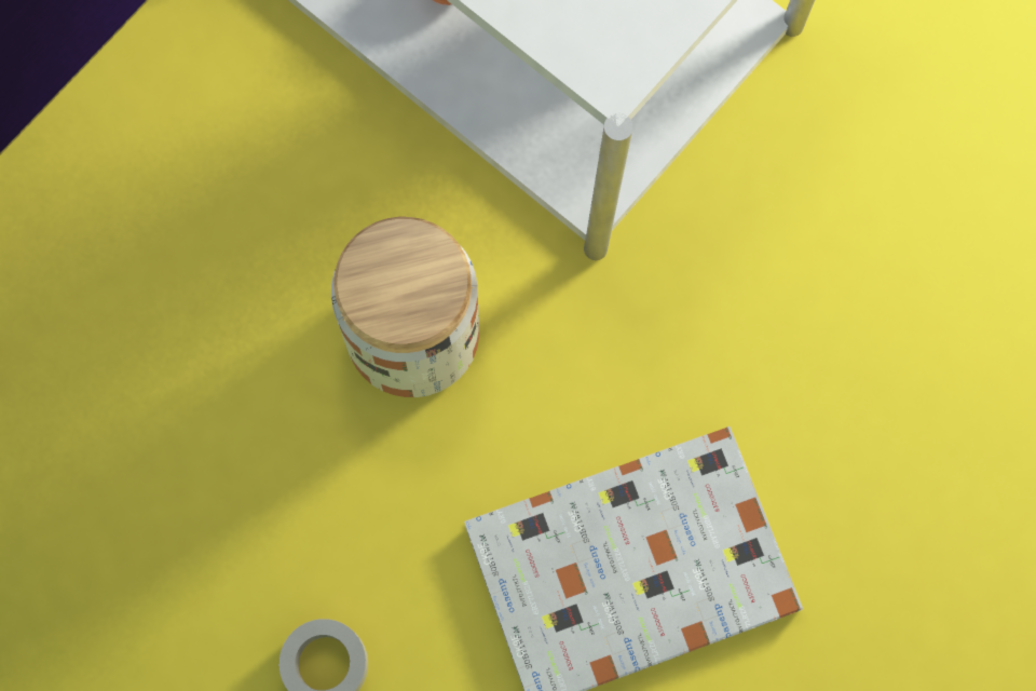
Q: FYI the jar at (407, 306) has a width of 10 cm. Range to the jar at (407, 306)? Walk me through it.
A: Real size = 10.0 cm (given)
Endpoints: (332, 307), (477, 307)
Apparent size = 477 - 332 = 145 px
Focal length ≈ 1680 px
Depth = focal length · real size / apparent size = 1680 · 10.0 / 145 = 115.9 cm
